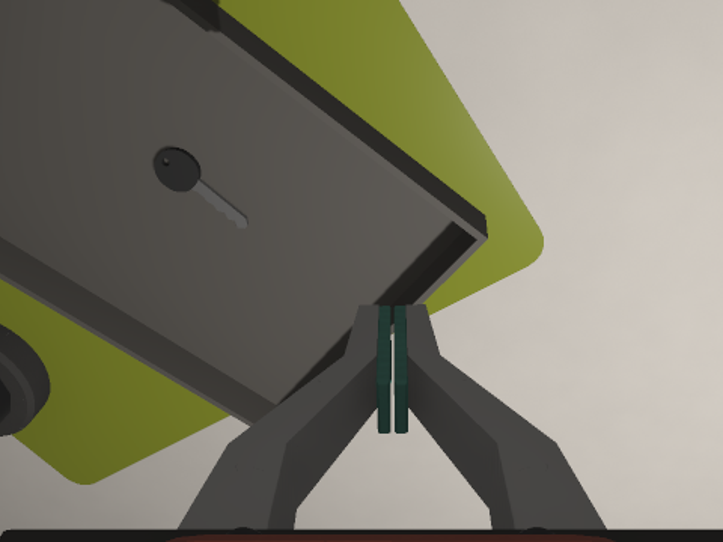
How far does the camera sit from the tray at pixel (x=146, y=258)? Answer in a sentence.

In camera coordinates, the tray at pixel (x=146, y=258) has a depth of 338 mm.

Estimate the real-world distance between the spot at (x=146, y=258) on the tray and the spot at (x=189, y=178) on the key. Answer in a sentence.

The Euclidean distance from the spot at (x=146, y=258) on the tray to the spot at (x=189, y=178) on the key measures 60 mm.

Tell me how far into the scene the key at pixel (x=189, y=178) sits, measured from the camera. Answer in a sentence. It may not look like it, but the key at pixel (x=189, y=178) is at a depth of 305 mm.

Measured from the camera, the key at pixel (x=189, y=178) is 305 mm away.

